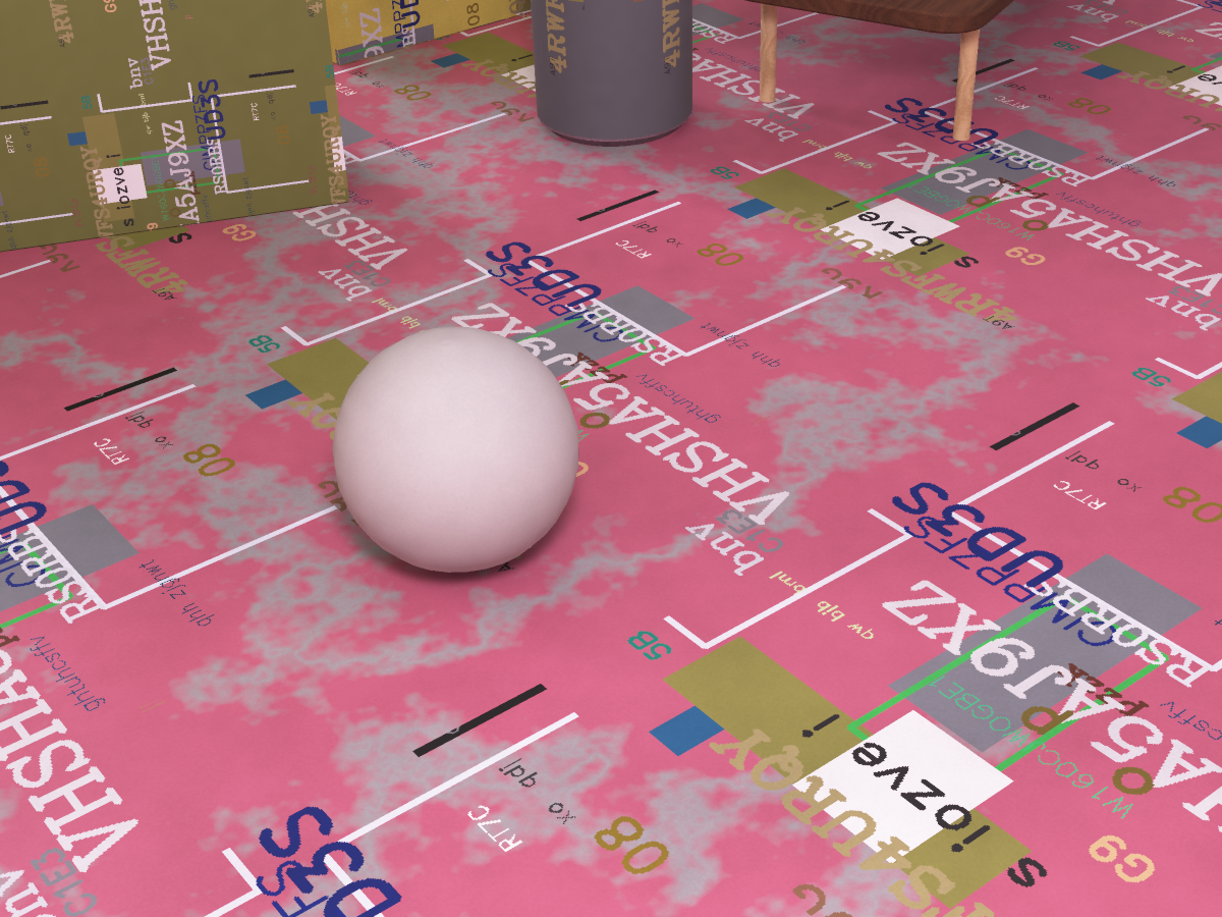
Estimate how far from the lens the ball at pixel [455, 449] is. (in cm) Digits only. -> 44.6
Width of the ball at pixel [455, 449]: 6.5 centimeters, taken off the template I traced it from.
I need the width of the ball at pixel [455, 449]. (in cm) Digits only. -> 6.5
